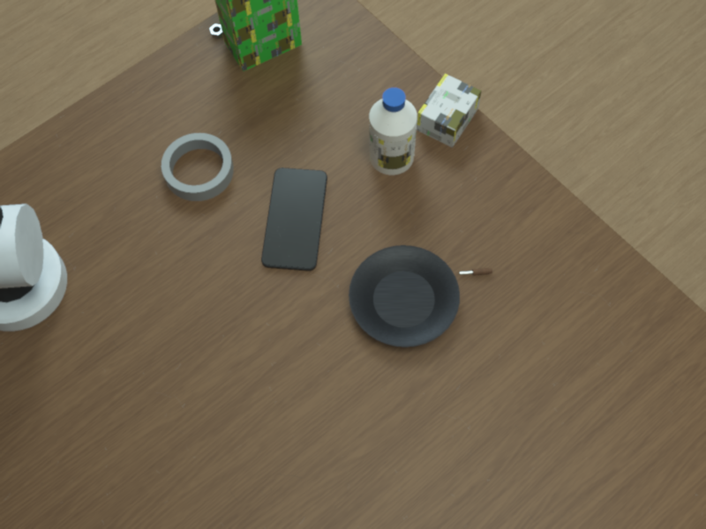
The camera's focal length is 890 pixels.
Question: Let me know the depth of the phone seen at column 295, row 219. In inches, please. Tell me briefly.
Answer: That's 48.5 inches.

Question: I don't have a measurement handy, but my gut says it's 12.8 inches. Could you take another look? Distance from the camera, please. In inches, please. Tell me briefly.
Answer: The depth is 48.5 inches.

